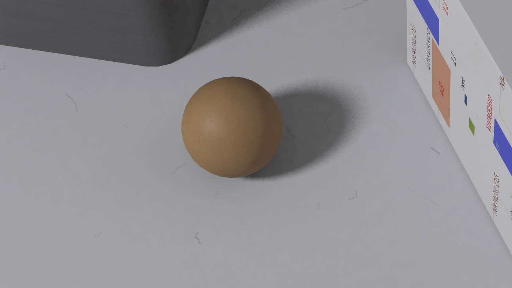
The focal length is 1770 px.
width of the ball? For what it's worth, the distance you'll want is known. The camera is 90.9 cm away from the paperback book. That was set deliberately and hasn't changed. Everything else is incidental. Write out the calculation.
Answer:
Depth: about 73.9 cm
Edge pixels: (196, 91), (267, 162)
Size in the image = sqrt((267 - 196)^2 + (162 - 91)^2) = 100 px
Actual size = depth * size in the image / focal length = 73.9 * 100 / 1770 = 4.2 cm
